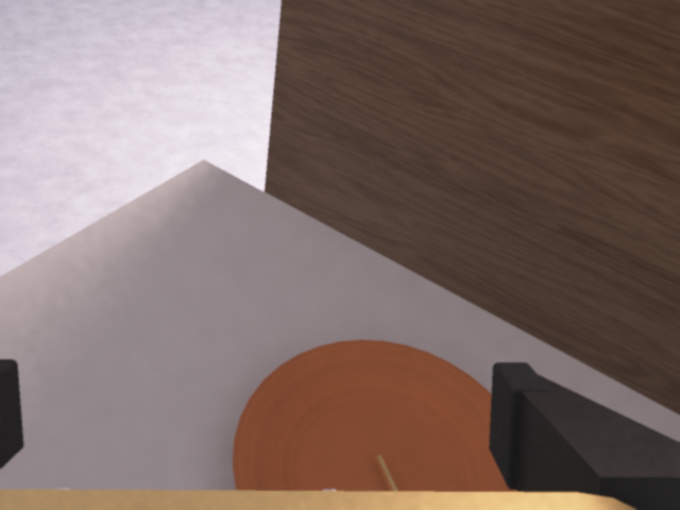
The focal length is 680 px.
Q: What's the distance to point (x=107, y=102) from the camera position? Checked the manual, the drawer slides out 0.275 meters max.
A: Approximately 2.032 meters.
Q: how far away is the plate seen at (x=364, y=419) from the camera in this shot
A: Approximately 0.472 meters.
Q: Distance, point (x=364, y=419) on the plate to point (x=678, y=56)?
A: Approximately 0.361 meters.
